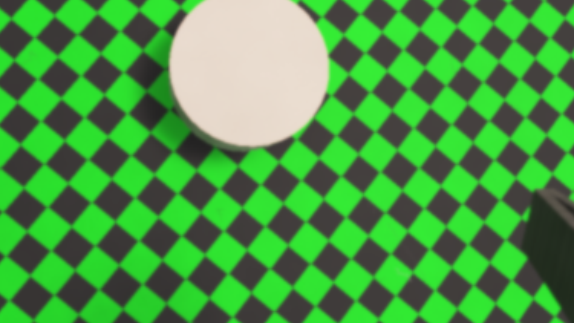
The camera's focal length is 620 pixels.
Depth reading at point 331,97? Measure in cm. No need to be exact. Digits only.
23
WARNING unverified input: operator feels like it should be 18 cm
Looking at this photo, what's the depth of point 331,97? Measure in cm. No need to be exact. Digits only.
23
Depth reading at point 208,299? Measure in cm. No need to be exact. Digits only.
22
